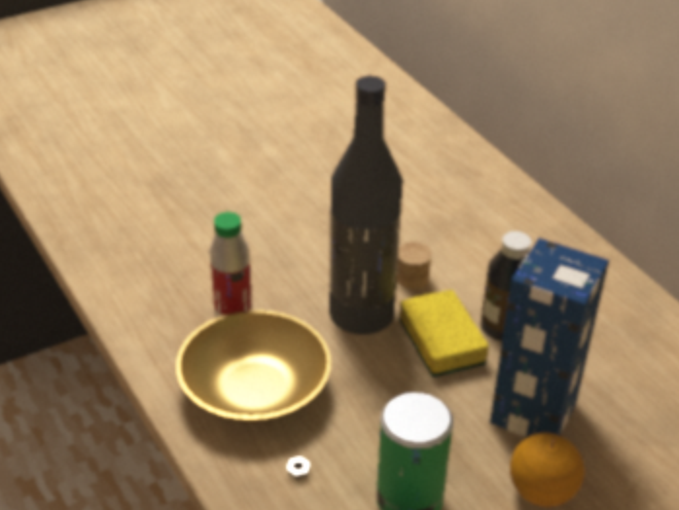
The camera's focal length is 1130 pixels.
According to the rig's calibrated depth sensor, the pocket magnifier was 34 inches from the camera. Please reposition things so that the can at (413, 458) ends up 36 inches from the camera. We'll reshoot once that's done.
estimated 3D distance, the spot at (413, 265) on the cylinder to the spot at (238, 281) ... 8.3 inches
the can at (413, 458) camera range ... 39.6 inches
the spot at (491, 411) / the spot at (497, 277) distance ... 5.9 inches
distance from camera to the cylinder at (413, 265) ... 52 inches
